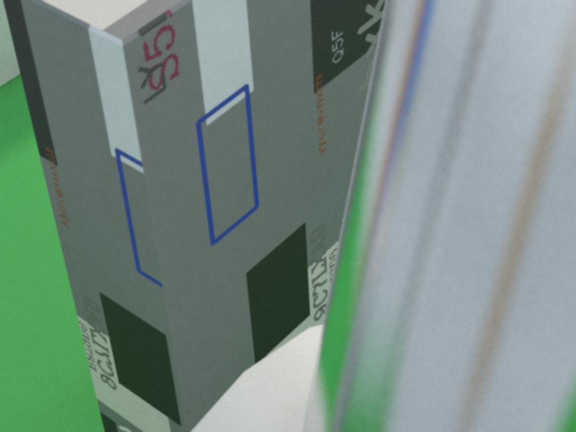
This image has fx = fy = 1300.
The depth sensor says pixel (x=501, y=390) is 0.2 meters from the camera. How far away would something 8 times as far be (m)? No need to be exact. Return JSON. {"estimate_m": 1.6}
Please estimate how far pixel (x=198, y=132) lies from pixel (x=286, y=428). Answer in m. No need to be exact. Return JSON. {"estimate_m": 0.1}
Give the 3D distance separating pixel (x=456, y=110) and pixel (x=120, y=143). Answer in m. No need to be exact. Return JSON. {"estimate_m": 0.16}
